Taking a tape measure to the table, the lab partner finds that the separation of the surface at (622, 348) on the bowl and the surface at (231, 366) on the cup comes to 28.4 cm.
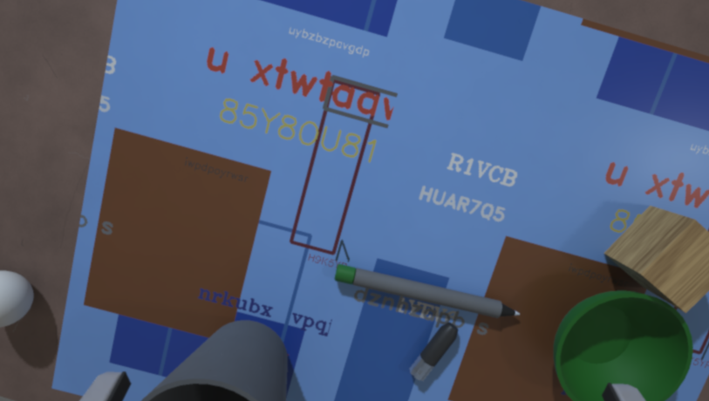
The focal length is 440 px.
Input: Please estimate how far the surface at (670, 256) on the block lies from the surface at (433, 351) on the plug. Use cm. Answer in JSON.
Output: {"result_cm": 16.7}
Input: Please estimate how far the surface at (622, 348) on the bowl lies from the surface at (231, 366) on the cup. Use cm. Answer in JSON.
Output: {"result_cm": 28.4}
